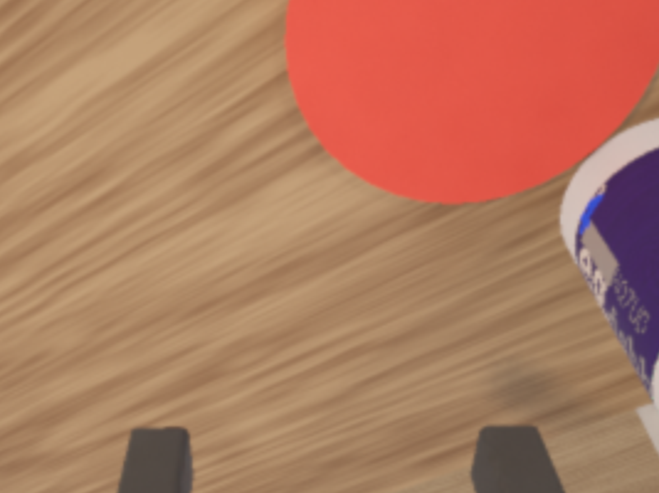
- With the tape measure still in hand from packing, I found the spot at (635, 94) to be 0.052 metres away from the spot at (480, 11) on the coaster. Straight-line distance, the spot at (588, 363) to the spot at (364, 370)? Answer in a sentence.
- I get 0.082 metres.
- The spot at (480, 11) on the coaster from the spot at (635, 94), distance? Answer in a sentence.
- I get 0.052 metres.
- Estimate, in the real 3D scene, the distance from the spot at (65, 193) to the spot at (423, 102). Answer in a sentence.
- I get 0.118 metres.
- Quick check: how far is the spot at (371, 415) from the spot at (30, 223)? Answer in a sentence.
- It comes to 0.15 metres.
